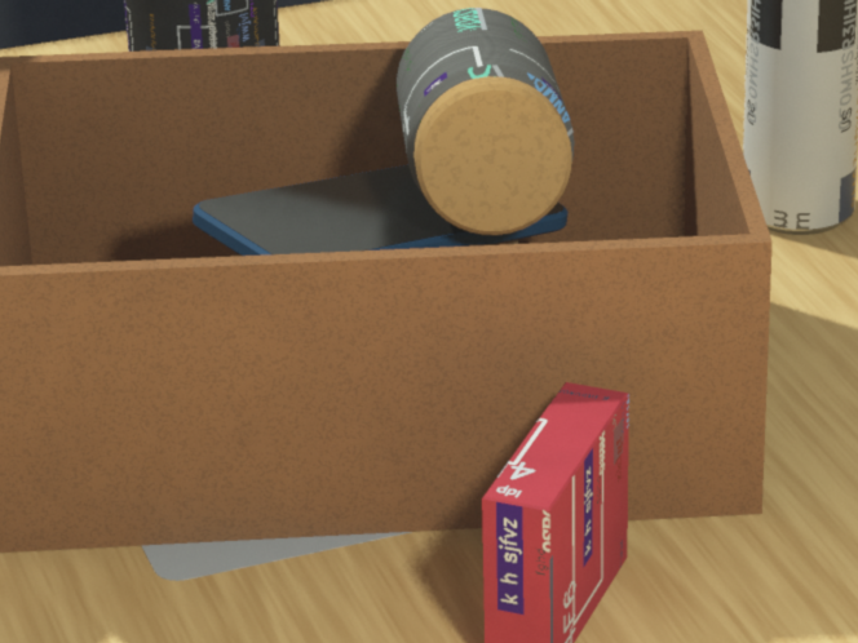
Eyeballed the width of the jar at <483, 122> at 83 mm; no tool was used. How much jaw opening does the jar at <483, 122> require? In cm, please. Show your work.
Distance from the camera ≈ 118.9 cm
Edge pixels: (406, 147), (561, 95)
Size in pixels = sqrt((561 - 406)^2 + (147 - 95)^2) = 163 px
Focal length ≈ 3060 px
True size = distance from the camera * size in pixels / focal length = 118.9 * 163 / 3060 = 6.3 cm
